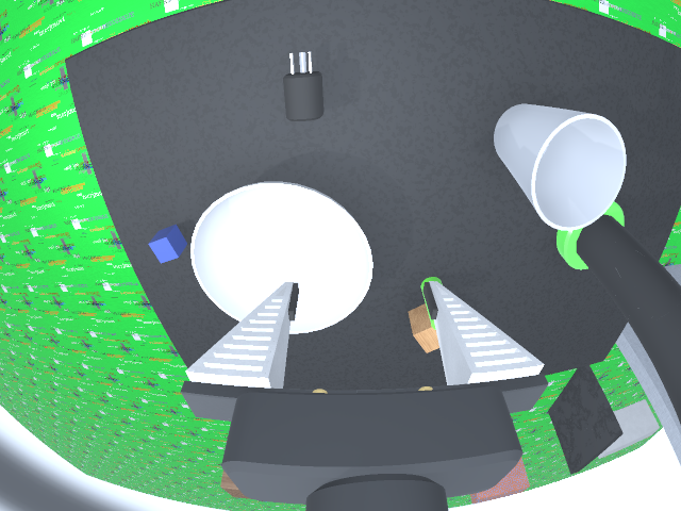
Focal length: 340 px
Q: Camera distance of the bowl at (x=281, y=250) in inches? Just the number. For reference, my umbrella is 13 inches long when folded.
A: 12.7
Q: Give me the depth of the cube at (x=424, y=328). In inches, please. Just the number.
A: 13.4
